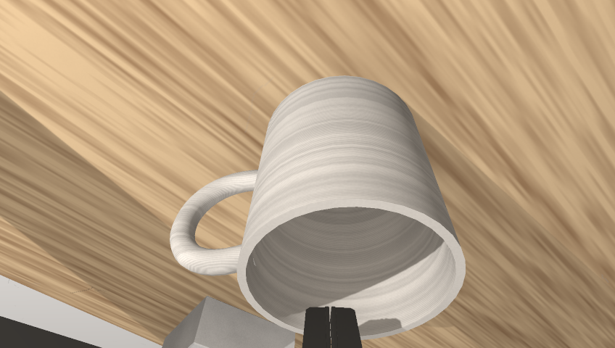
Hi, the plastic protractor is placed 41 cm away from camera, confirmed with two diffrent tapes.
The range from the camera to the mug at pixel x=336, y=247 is 18.5 cm.
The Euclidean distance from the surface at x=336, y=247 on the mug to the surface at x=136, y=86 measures 12 cm.
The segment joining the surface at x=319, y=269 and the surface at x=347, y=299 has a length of 1.9 cm.
